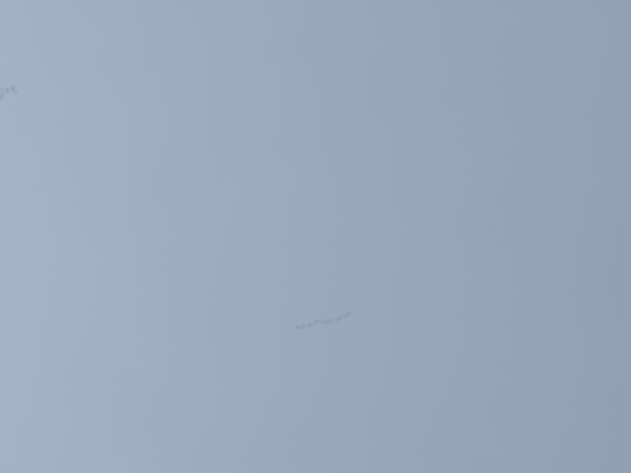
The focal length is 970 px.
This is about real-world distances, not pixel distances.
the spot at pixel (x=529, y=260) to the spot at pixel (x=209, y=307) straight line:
3 inches
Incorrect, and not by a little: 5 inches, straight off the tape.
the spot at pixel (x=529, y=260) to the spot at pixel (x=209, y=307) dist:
5 inches
